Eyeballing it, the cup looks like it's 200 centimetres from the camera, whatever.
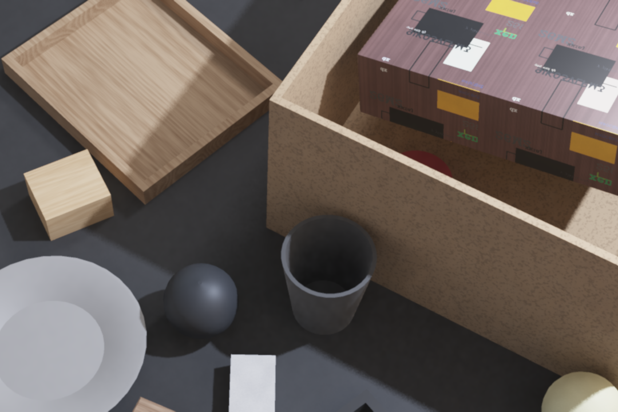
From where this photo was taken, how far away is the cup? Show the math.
Actual size ≈ 6.7 cm
Edges: (281, 253), (364, 291)
Size in pixels = √((364 - 281)² + (291 - 253)²) = 91 px
Focal length ≈ 1310 px
Depth = focal length · actual size / size in pixels = 1310 · 6.7 / 91 = 96.5 cm
